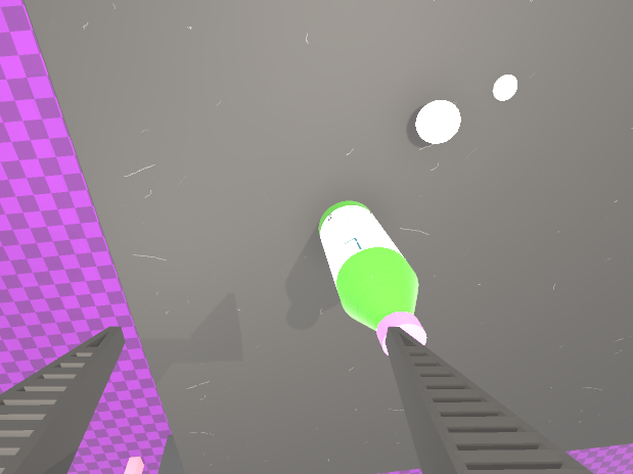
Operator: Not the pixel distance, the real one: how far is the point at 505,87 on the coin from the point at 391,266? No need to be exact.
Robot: Somewhere around 9 inches.
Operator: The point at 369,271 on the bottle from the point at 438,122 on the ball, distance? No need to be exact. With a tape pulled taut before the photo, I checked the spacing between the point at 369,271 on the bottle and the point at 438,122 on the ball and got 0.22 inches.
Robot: About 6 inches, going by the photo. Is 0.22 inches a typo?
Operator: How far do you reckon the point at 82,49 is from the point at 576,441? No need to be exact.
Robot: approx 36 inches
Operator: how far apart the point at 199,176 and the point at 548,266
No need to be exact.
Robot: Looks like 17 inches.
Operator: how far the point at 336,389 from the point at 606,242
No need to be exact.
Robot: 16 inches or so.
